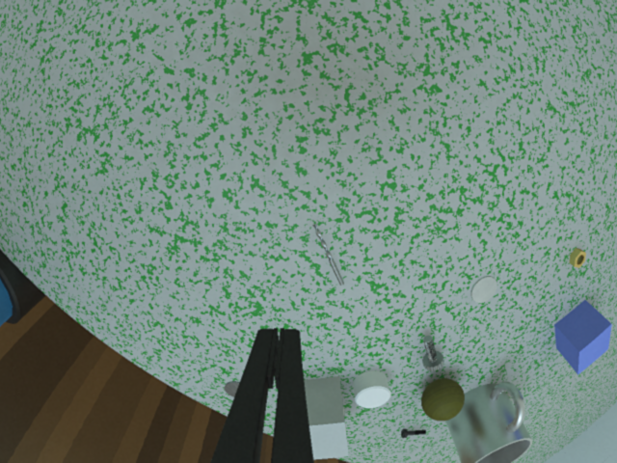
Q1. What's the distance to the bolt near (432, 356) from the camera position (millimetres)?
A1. Roughly 231 mm

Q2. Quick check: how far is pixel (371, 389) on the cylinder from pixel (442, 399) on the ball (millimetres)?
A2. Roughly 68 mm

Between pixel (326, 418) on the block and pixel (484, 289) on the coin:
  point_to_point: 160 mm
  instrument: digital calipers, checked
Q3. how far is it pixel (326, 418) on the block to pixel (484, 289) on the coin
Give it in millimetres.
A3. 160 mm

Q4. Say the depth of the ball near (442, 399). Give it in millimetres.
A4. Roughly 223 mm

